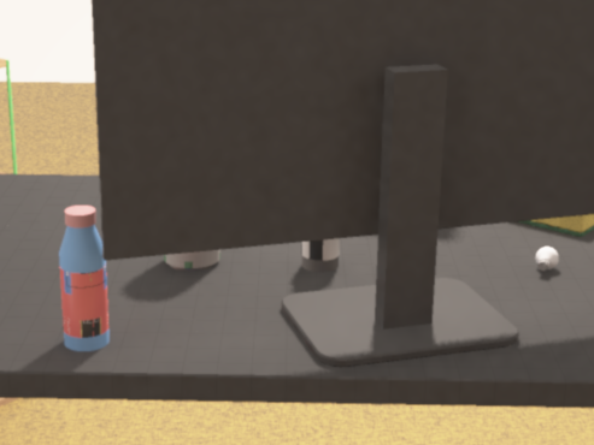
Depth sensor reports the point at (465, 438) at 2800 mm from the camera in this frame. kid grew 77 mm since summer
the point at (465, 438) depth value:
2800 mm.
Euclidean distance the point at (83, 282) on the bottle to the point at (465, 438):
1751 mm.
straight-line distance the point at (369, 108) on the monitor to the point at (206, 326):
316 mm.
